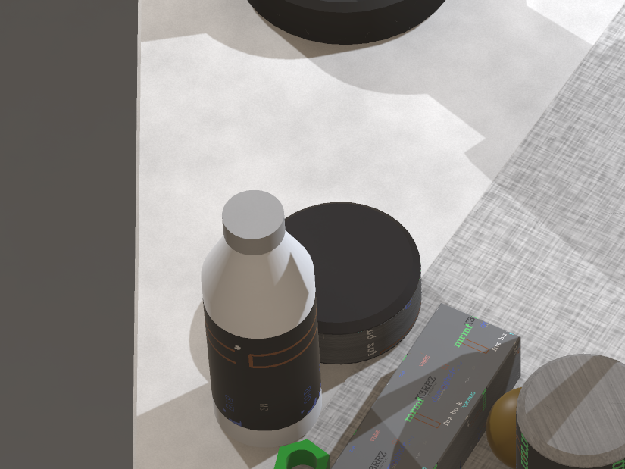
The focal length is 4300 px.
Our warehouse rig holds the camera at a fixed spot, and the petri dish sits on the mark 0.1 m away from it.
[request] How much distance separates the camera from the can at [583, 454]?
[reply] 2.03 m
